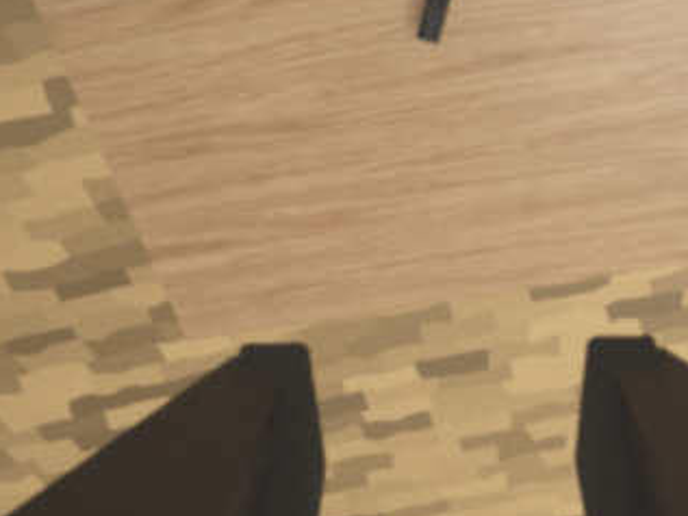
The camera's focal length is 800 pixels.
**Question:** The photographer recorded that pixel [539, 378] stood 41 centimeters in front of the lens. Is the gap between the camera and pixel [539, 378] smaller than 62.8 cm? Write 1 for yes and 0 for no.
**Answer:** 1

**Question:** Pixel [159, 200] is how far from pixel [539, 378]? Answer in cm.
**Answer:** 20.9 cm

